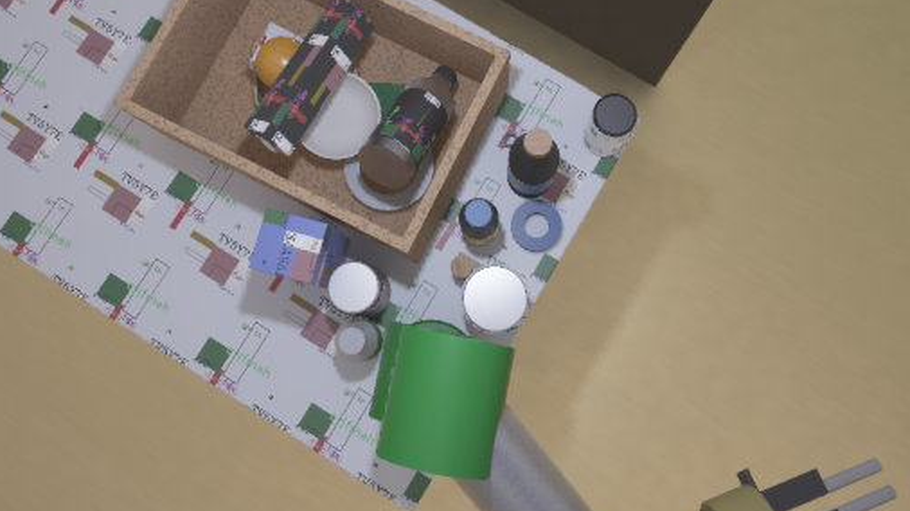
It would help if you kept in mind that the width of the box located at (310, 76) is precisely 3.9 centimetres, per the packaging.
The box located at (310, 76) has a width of 3.9 centimetres.
